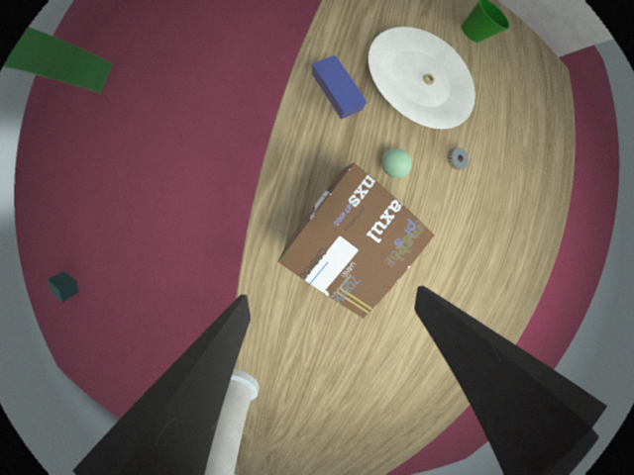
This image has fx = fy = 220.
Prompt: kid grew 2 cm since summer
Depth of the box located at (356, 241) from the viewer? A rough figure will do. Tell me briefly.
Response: It's roughly 22 cm from the lens.

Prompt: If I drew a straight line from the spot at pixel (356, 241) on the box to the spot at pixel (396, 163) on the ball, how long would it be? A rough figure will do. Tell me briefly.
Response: Roughly 11 cm in a straight line.

